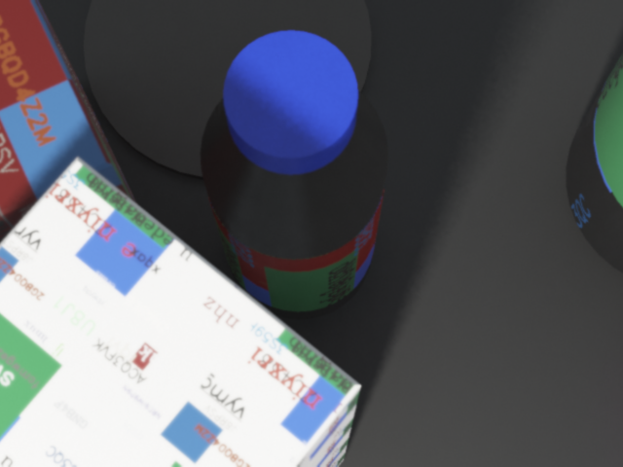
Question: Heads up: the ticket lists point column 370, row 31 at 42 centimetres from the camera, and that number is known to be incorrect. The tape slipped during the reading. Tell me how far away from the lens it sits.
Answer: Roughly 46.8 centimetres.

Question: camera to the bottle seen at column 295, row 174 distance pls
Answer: About 32 centimetres.

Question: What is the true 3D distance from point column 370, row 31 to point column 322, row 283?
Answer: I'd say 11.1 centimetres.

